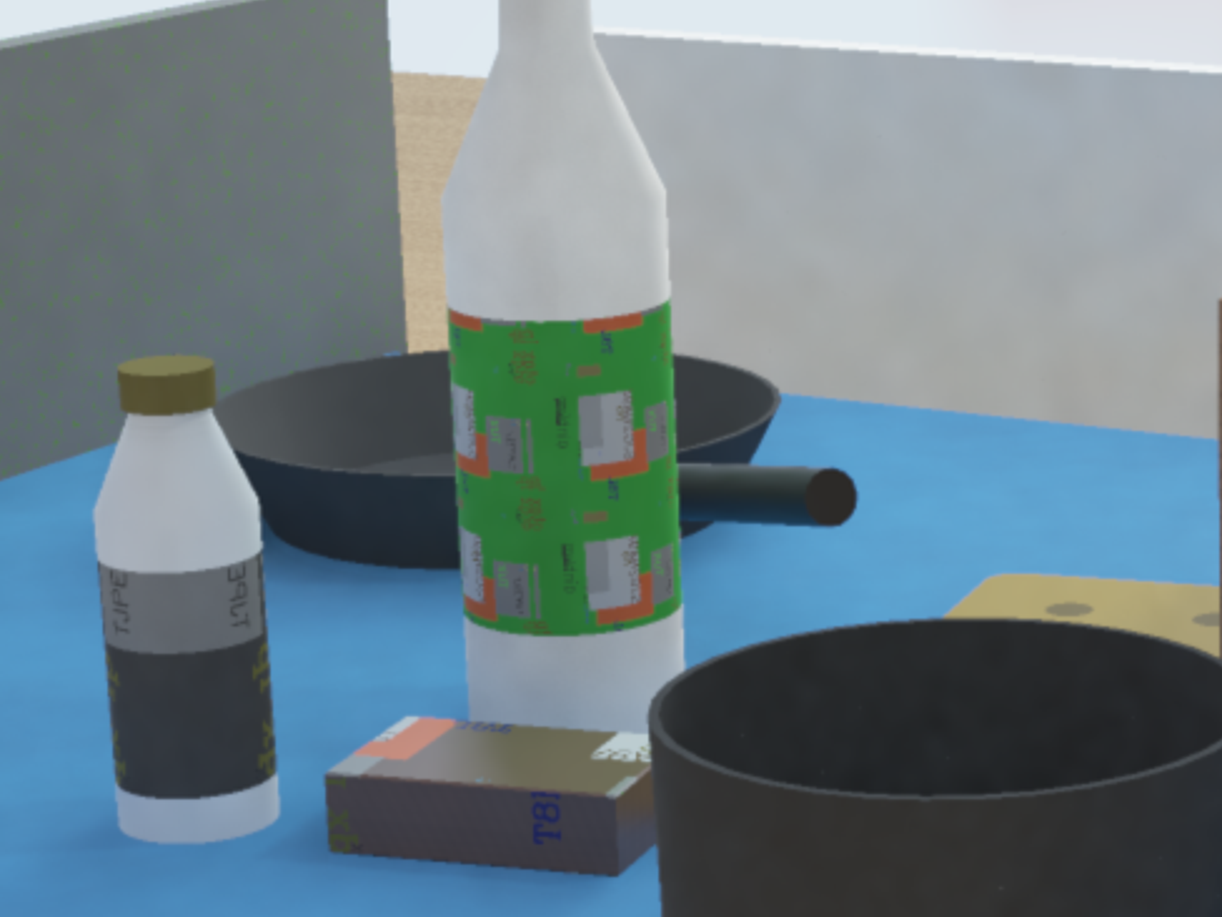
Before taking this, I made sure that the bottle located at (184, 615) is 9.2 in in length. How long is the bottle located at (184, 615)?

9.2 in, as you mentioned.

